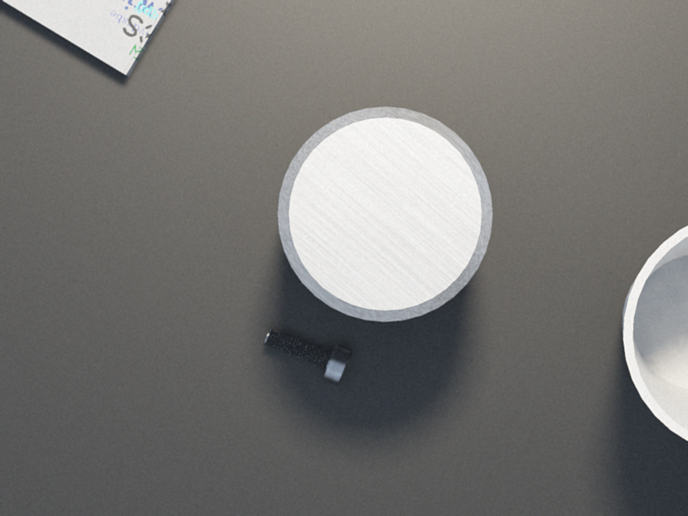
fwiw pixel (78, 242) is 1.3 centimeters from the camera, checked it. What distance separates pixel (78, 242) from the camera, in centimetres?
I think there's been a mix-up: it looks like 94.2 centimeters, not 1.3 centimeters.

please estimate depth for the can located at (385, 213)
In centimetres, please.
~83.2 centimeters

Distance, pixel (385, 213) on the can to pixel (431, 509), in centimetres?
~16 centimeters

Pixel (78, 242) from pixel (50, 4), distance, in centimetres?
~9.3 centimeters

